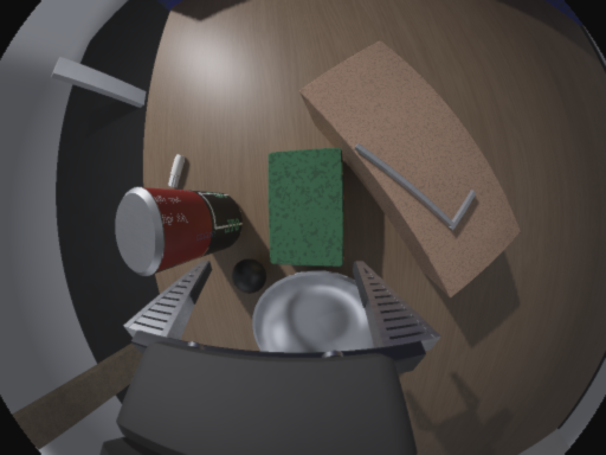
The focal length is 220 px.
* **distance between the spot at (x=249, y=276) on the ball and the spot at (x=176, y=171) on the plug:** 166 mm
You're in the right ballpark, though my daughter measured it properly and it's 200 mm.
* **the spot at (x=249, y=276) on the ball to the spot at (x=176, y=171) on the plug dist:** 200 mm
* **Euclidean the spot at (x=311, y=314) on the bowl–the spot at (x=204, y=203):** 192 mm
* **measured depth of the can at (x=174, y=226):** 156 mm
